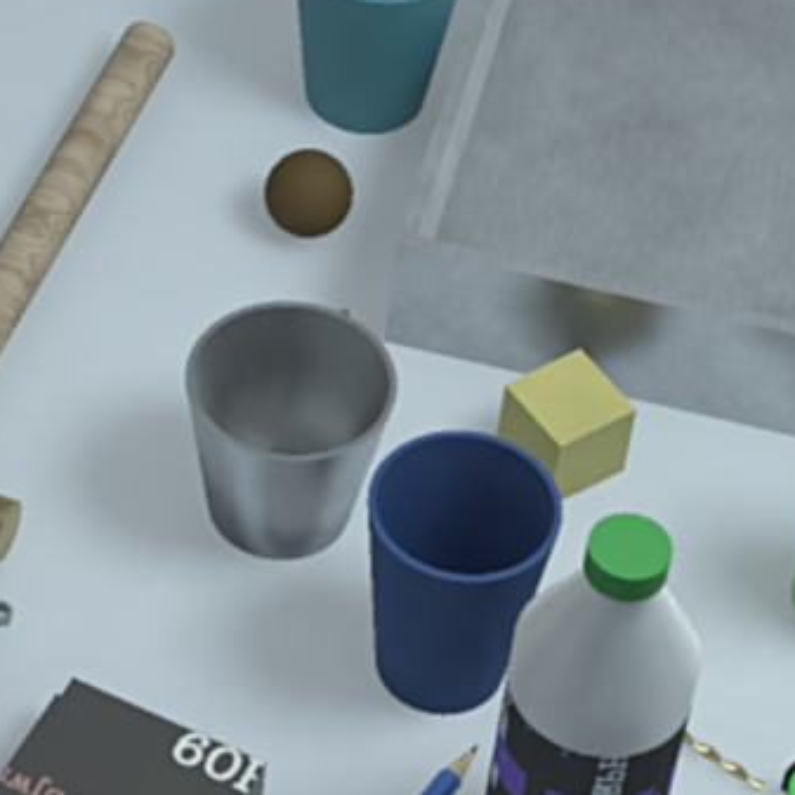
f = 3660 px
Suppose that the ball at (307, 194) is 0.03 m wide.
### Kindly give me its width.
0.03 m

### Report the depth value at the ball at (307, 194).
approx. 1.25 m

